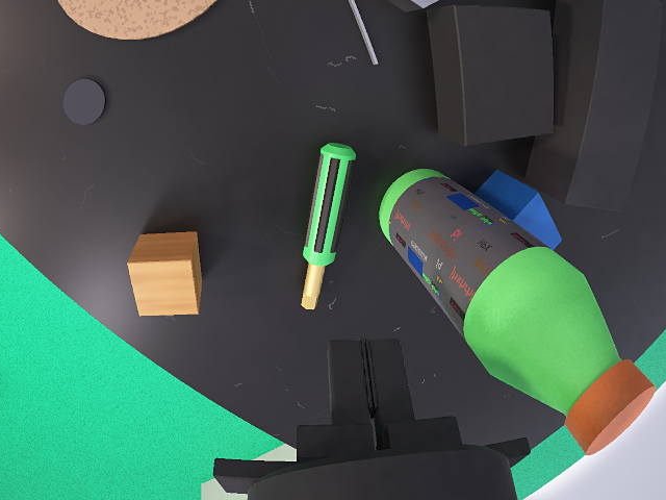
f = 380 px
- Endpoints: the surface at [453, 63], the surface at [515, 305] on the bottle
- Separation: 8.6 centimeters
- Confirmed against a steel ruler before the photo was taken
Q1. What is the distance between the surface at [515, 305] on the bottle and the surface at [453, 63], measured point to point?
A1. 8.6 centimeters.

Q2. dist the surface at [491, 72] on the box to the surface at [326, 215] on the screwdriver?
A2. 8.1 centimeters.

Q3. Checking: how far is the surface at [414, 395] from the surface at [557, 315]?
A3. 16.9 centimeters.

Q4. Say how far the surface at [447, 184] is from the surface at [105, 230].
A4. 13.4 centimeters.

